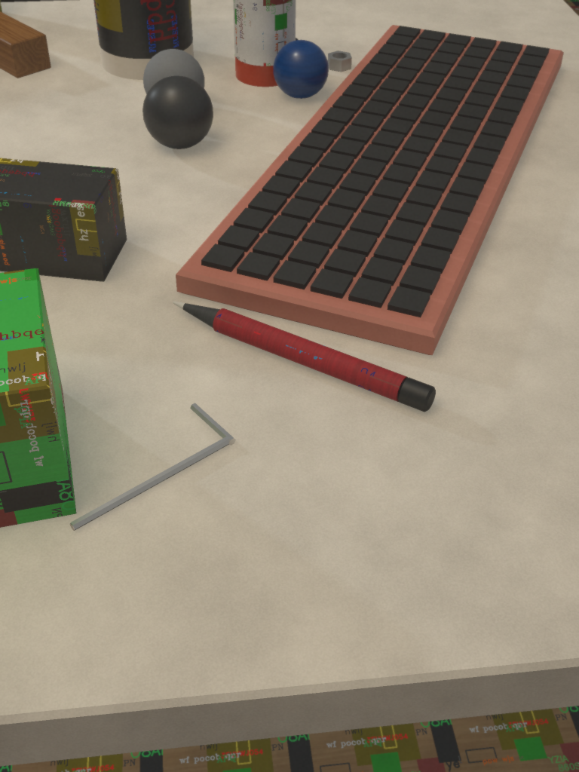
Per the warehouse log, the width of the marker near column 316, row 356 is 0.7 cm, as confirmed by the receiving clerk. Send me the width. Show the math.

True size ≈ 0.7 cm, as given
So the width is 0.7 cm.
